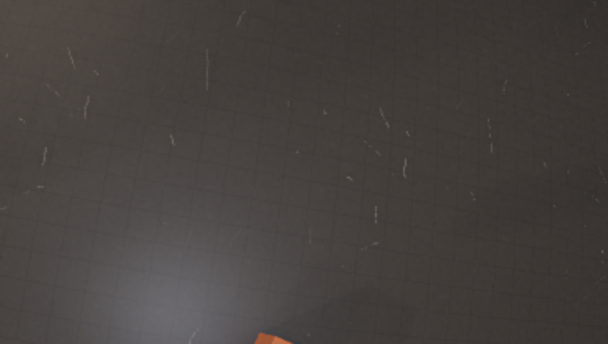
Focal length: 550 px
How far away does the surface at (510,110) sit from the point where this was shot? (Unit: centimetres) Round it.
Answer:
33 cm
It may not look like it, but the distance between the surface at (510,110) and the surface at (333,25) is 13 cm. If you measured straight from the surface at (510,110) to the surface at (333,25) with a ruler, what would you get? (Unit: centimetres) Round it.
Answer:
13 cm
